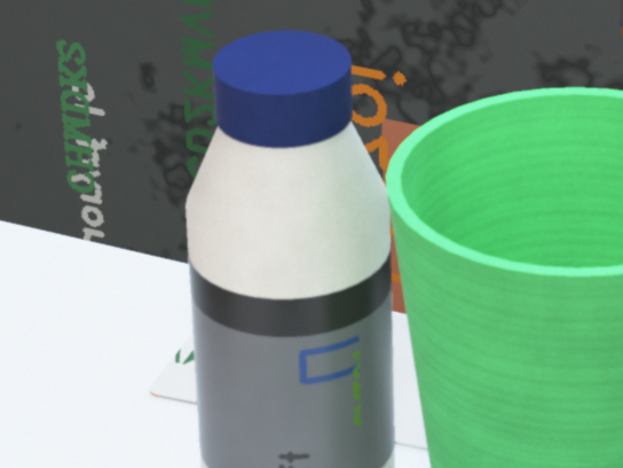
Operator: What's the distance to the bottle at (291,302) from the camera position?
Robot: It's roughly 28.1 inches from the lens.
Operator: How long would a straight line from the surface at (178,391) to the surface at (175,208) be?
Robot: About 19.3 inches apart.
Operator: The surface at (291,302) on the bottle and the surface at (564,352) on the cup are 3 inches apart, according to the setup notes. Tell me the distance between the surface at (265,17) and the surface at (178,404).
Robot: I get 17.7 inches.
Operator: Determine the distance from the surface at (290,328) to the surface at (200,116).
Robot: It comes to 22 inches.
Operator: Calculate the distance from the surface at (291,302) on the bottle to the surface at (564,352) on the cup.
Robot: 3 inches
